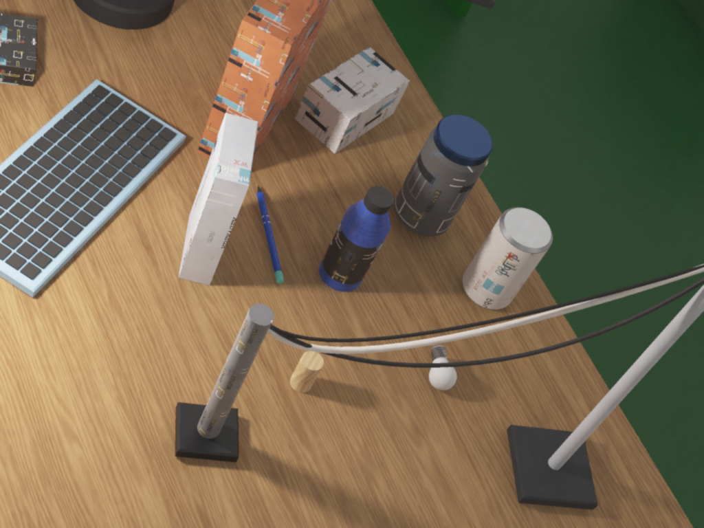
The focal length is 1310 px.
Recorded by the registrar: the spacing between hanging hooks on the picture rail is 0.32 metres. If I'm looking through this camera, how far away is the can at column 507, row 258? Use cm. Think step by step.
Actual span ~ 6.4 cm
Opposite edges: (483, 243), (529, 274)
Span in pixels = sqrt((529 - 483)**2 + (274 - 243)**2) = 55 px
Depth = focal length * actual span / span in pixels = 1310 * 6.4 / 55 = 152.4 cm
